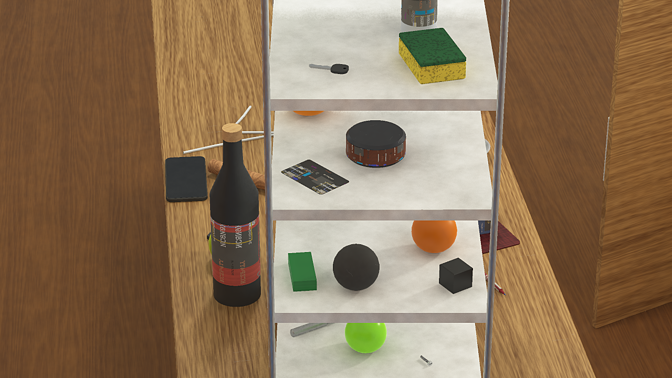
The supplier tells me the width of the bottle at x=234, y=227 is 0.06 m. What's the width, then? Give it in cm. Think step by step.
Actual size = 6.0 cm (your figure)
Answer: 6.0 cm
